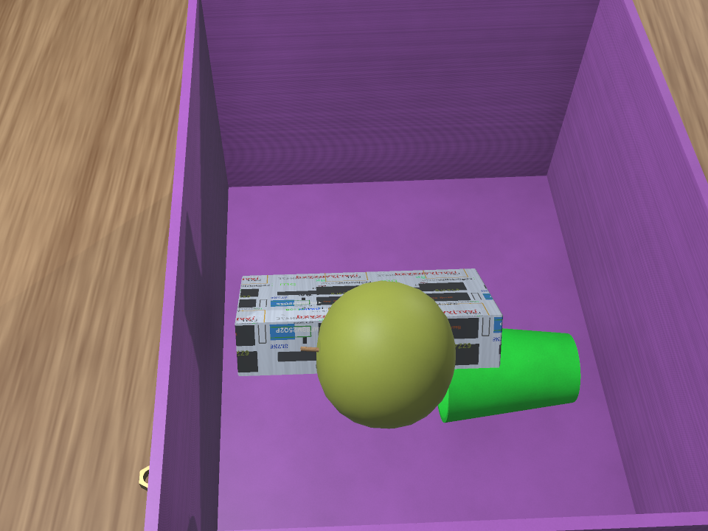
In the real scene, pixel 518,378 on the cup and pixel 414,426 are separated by 3.5 inches, point to point.
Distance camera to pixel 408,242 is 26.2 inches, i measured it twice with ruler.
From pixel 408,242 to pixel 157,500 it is 14.5 inches.
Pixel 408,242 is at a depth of 26.2 inches.
